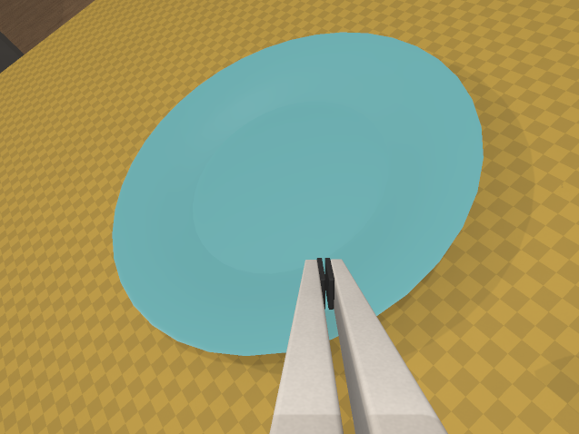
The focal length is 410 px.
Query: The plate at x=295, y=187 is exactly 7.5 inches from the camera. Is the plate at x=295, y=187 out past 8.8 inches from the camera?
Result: Nope.
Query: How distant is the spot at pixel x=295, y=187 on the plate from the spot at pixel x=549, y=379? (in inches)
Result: Measured point to point, the spot at pixel x=295, y=187 on the plate and the spot at pixel x=549, y=379 are 4.6 inches apart.
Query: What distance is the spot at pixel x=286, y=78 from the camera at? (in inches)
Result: Seen from the camera, the spot at pixel x=286, y=78 lies at a depth of 8.9 inches.
